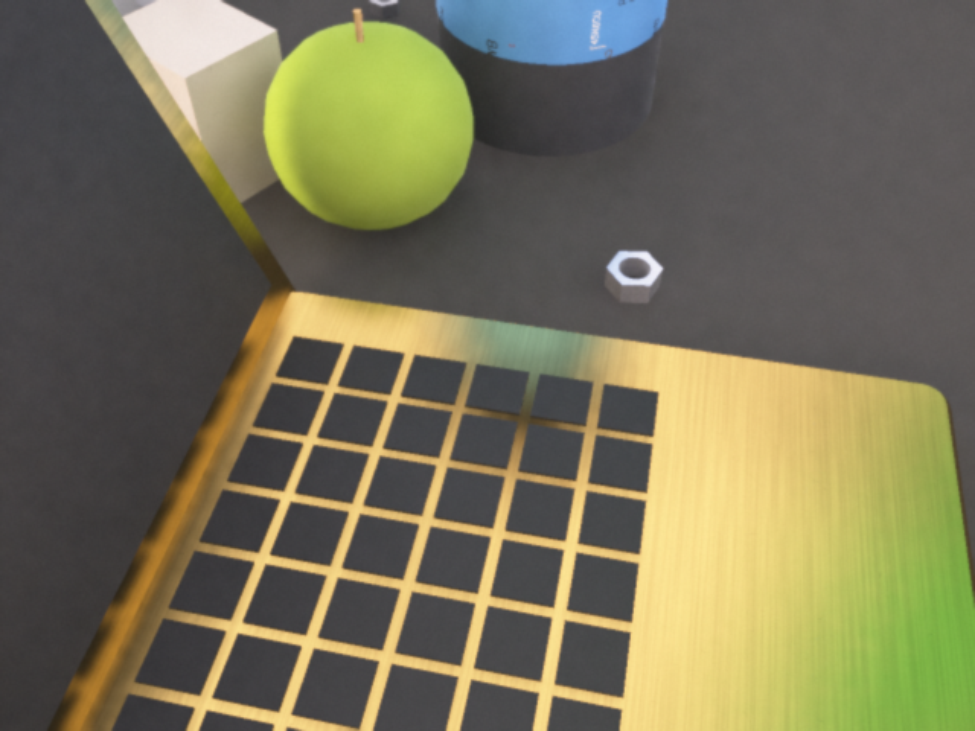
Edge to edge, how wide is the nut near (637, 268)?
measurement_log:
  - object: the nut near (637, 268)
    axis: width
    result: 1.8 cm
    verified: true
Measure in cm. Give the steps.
Real size ~ 1.8 cm (given)
So the width is 1.8 cm.
